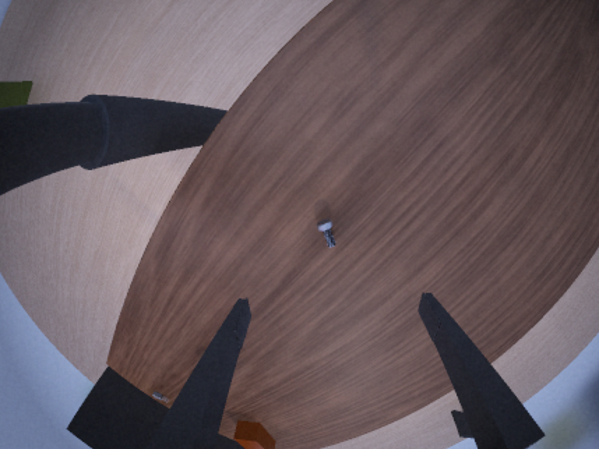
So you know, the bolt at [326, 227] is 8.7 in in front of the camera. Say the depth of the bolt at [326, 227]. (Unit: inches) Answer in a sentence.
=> It's 8.7 in away.
